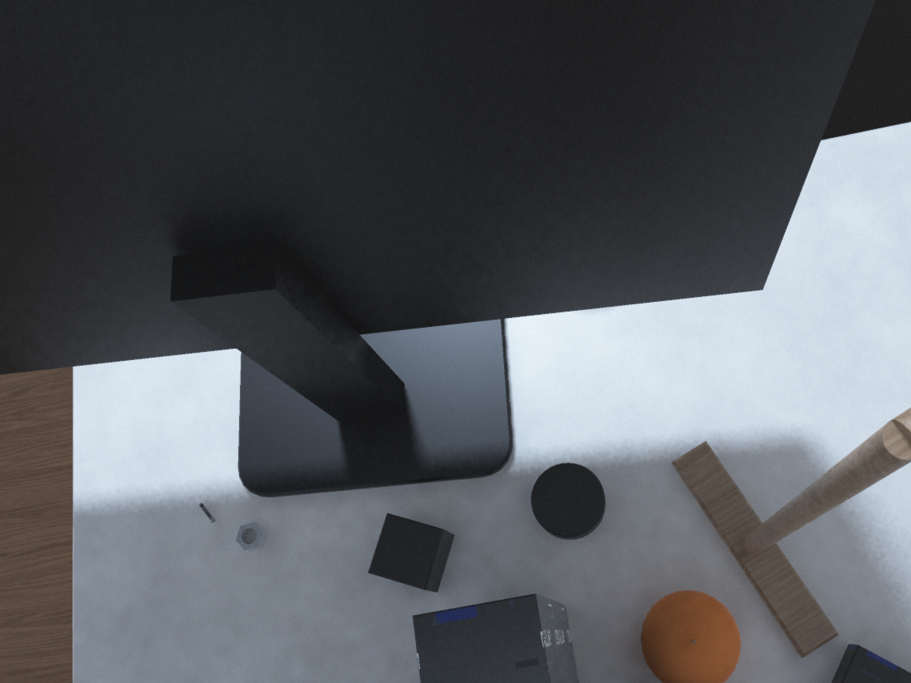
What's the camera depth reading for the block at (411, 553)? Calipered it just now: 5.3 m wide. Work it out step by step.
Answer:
5.3 m can't be right, so I'll go by the picture.
Physical size ≈ 5.3 cm
Edges: (377, 542), (446, 563)
Apparent size = √((446 - 377)² + (563 - 542)²) = 72 px
Focal length ≈ 880 px
Distance from the camera = focal length · physical size / apparent size = 880 · 5.3 / 72 = 64.8 cm
